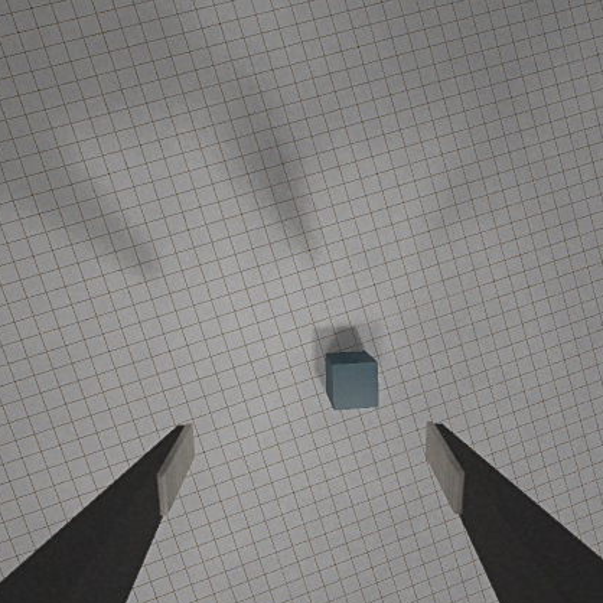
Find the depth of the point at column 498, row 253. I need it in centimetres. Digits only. 18.9
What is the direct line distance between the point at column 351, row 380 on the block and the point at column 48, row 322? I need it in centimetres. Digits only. 14.6
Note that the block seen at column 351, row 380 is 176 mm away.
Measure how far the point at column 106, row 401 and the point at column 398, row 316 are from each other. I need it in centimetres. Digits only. 16
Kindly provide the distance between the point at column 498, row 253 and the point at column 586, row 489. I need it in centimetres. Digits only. 15.1
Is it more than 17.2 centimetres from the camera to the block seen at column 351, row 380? yes
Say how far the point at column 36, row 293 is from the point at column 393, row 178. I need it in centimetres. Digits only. 19.2
